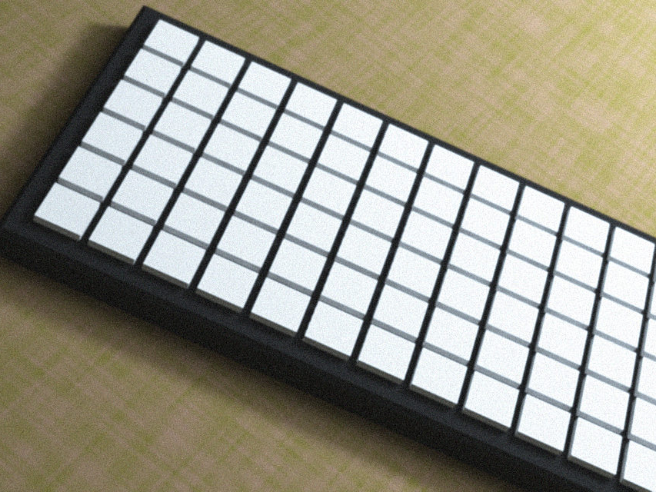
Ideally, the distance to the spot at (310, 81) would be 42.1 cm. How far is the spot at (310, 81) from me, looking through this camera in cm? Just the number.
52.1
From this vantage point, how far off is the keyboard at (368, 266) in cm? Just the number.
46.7
